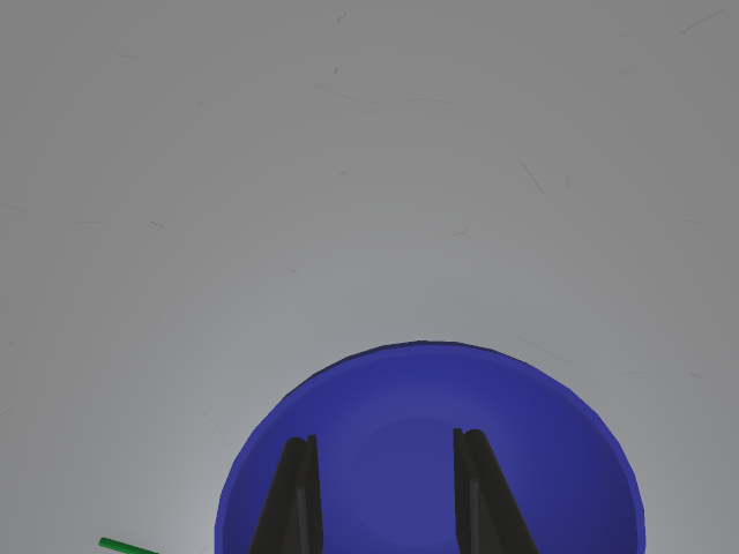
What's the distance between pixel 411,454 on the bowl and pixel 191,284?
Around 12.2 cm
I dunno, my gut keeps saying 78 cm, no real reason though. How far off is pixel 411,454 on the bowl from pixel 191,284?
Around 12.2 cm
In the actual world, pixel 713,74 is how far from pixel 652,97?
Around 2.5 cm
